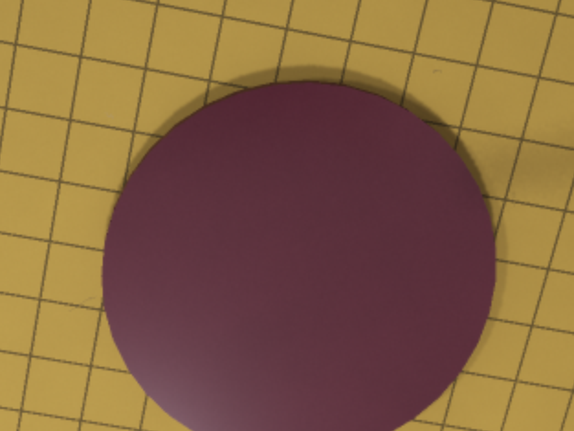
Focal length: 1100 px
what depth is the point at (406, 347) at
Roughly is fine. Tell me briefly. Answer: It's 28cm away.
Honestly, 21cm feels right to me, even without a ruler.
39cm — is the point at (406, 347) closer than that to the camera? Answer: Yes
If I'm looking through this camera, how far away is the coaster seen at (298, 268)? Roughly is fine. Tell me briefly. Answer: Maybe 27cm.
